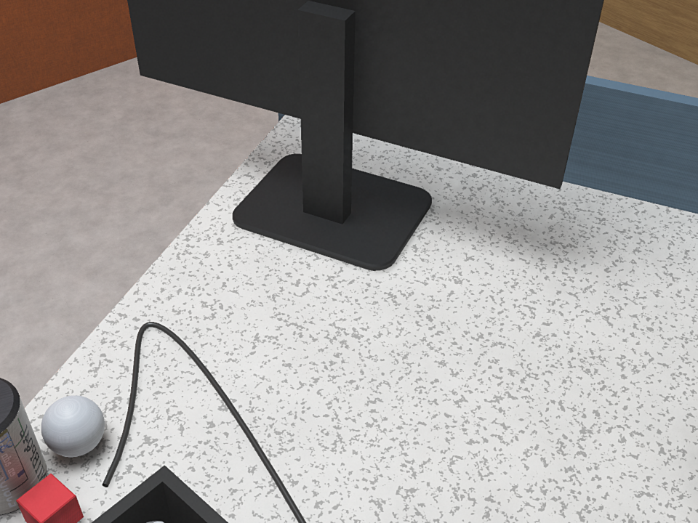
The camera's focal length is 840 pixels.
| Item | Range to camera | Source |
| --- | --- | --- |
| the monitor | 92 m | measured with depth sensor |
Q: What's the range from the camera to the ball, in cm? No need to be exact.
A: 76cm
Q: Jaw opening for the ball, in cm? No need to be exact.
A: 6cm
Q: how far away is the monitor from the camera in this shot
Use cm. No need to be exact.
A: It looks closer to 92cm, so I'd double-check that 92 m.
